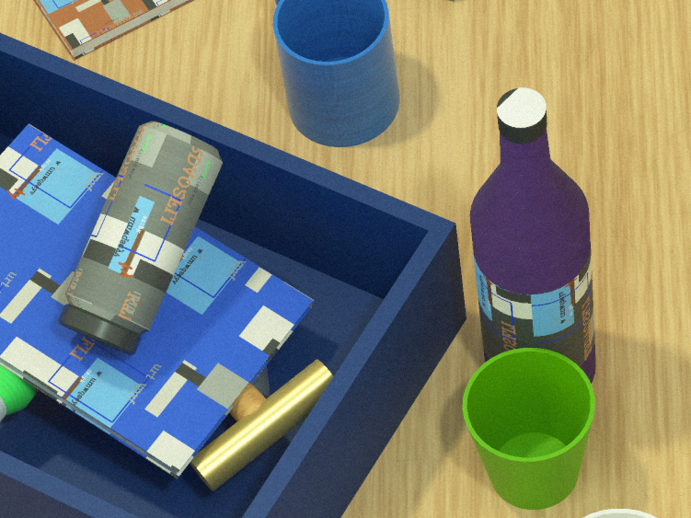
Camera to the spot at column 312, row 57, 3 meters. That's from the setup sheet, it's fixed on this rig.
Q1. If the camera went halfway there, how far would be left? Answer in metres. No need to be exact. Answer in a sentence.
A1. That comes to 1.5 meters.

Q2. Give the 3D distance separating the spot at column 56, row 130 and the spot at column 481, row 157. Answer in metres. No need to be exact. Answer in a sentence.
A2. I get 0.4 meters.

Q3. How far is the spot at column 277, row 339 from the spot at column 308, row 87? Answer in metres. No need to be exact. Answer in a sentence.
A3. I get 0.3 meters.

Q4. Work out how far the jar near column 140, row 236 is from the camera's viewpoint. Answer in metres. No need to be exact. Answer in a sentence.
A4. It's 2.7 meters away.

